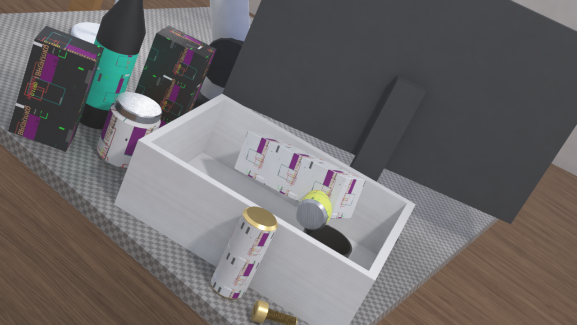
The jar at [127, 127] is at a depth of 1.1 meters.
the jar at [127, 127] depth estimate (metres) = 1.1
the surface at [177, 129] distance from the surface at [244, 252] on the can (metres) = 0.24
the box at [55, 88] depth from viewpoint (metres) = 1.07
